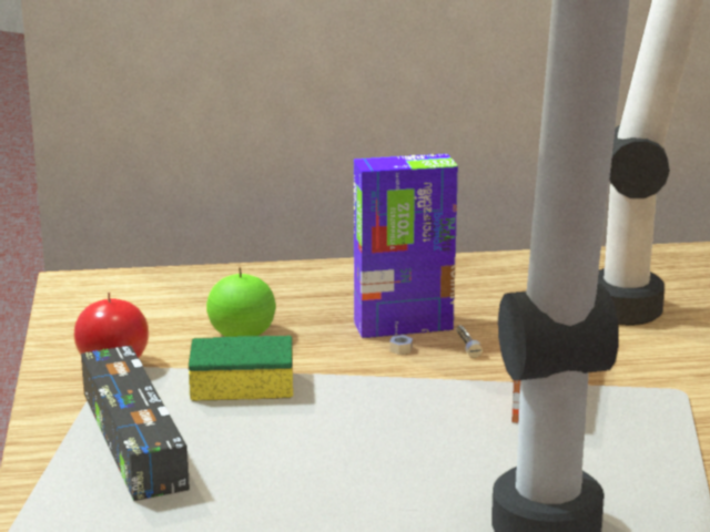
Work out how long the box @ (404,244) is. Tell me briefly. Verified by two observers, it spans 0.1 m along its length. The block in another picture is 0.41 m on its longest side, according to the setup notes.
The span of the box @ (404,244) along its longest direction is 0.1 m.
